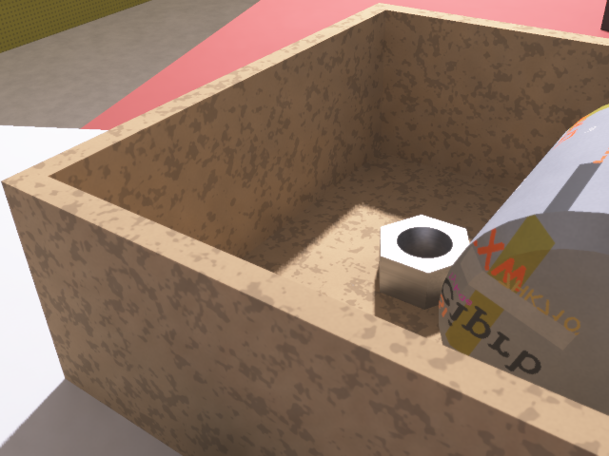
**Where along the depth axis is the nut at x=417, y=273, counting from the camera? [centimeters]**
23.1 cm

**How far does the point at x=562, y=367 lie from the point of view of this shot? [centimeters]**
15.6 cm

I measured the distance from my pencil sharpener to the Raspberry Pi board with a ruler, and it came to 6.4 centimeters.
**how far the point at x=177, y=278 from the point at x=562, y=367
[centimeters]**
9.2 cm

